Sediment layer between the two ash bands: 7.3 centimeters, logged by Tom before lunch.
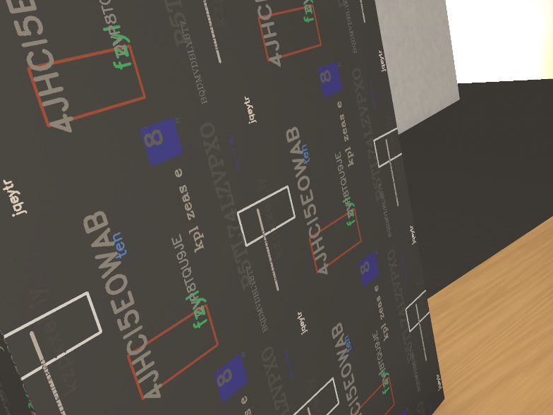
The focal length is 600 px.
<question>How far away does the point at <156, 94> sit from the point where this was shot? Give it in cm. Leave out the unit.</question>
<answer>14.4</answer>
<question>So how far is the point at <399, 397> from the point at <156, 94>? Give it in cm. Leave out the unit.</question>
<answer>15.1</answer>
